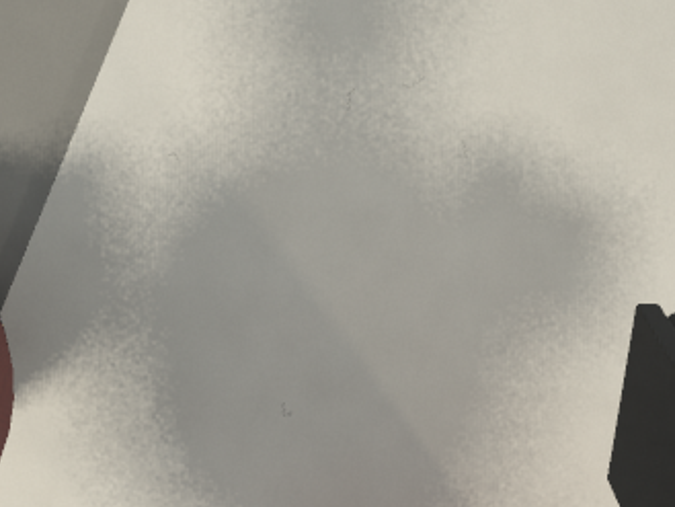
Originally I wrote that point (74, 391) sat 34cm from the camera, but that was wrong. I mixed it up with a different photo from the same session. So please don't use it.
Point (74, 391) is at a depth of 26cm.
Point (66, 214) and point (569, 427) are 14cm apart.
